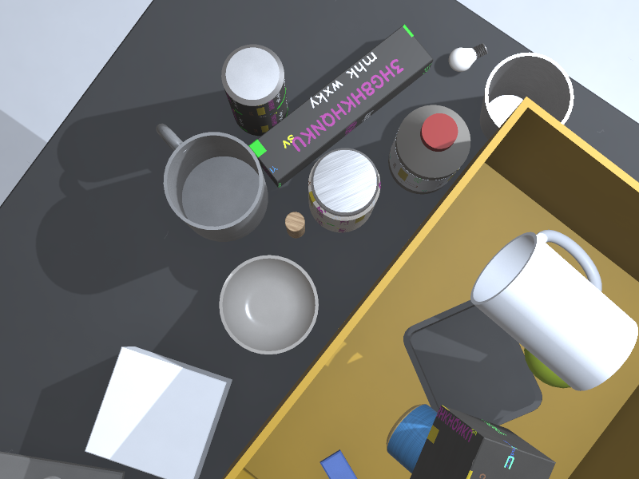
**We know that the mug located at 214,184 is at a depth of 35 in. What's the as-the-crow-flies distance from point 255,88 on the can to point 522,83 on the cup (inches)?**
9.6

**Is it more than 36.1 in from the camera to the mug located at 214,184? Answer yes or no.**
No.

